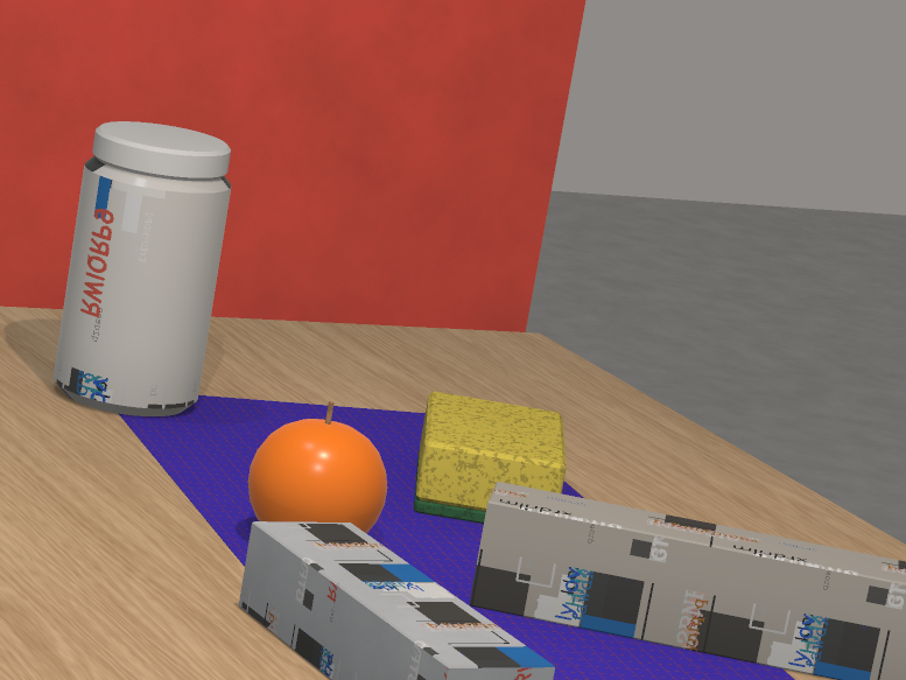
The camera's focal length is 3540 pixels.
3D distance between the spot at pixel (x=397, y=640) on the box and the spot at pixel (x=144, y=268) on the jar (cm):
42
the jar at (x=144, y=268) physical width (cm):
7
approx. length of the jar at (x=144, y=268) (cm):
15
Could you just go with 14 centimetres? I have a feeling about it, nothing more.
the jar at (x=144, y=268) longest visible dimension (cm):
15
